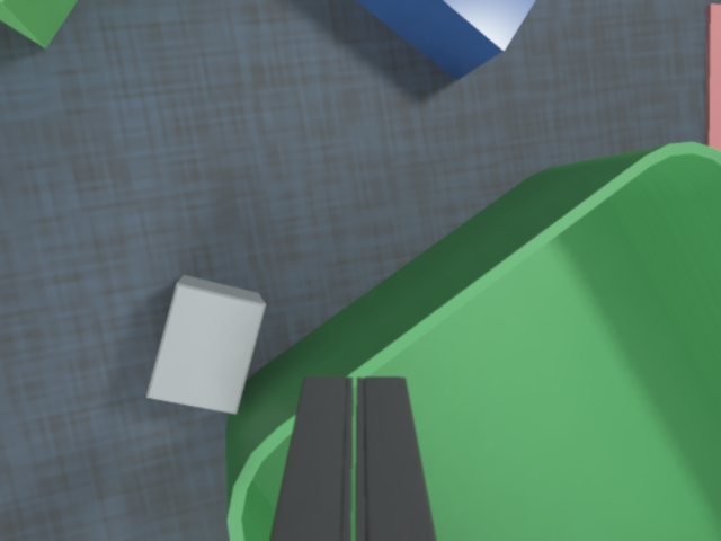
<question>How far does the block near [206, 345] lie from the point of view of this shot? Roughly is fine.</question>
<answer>17 cm.</answer>
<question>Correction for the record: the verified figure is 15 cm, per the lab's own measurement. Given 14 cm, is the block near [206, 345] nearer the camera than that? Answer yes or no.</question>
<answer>No.</answer>
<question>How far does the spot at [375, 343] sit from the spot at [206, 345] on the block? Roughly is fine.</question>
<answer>5 cm.</answer>
